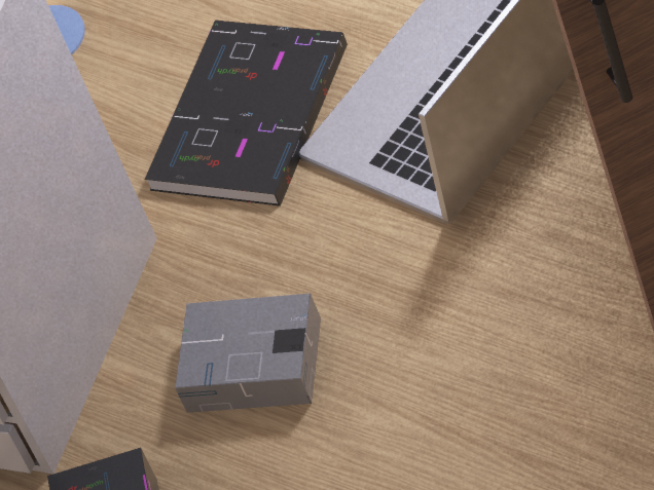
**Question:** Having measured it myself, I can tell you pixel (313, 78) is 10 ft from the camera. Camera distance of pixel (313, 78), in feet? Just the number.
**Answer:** 10

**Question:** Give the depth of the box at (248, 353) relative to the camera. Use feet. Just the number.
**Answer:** 9.4

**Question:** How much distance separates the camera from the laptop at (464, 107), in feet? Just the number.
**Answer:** 9.4

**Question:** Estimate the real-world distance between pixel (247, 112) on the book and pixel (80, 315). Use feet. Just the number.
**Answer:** 0.9

